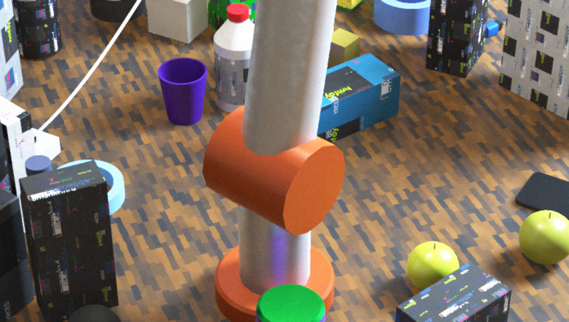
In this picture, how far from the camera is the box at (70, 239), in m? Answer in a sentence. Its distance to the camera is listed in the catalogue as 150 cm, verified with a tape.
The answer is 1.5 m.
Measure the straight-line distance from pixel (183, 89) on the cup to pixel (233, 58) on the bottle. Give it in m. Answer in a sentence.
It comes to 0.08 m.
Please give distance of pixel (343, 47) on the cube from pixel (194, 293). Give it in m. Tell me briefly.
0.53 m
